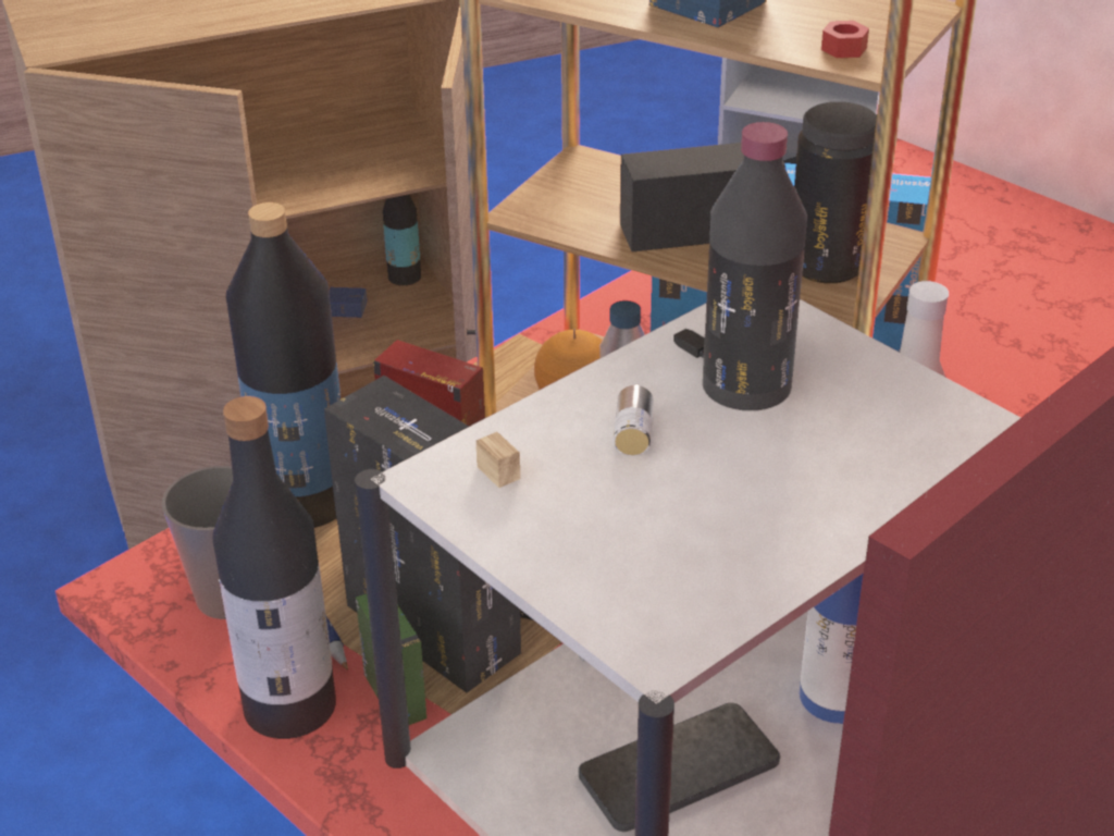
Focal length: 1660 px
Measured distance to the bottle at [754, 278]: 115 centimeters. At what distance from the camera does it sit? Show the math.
Distance: about 115.0 cm, as given
No estimate is needed, so the answer is 115.0 cm.
